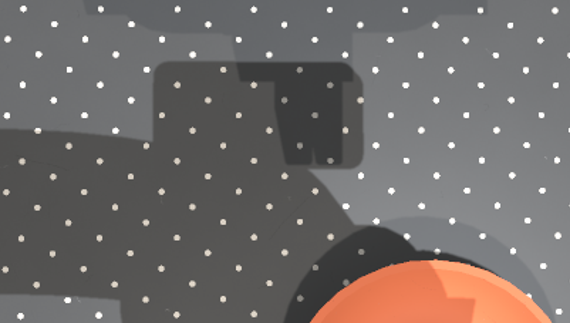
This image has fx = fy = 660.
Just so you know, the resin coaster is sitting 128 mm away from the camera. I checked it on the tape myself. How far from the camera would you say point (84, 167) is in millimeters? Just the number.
259
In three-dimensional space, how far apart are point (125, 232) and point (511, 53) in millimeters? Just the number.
160
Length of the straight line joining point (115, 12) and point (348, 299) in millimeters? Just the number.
139
